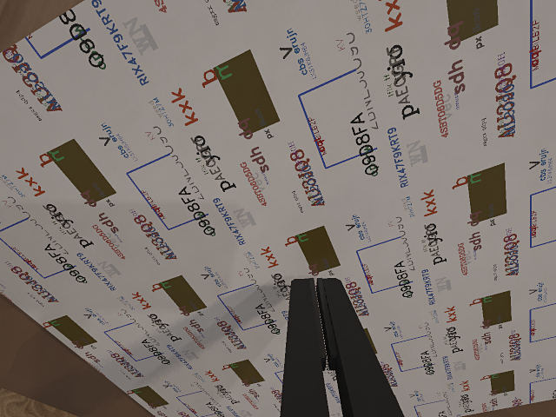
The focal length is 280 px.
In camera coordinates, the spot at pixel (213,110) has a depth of 0.071 m.
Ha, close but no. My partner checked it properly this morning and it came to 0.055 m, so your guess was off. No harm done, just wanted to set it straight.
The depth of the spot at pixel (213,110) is 0.055 m.
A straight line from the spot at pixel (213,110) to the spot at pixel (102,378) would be 0.108 m long.
